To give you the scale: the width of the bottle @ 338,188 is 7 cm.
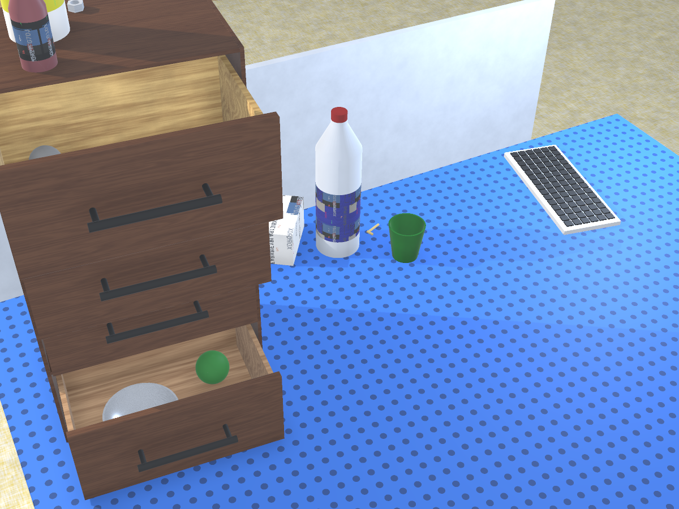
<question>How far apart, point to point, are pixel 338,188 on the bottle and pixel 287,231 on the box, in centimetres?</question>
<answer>about 11.1 cm</answer>
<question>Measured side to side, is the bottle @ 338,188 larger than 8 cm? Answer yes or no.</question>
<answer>no</answer>
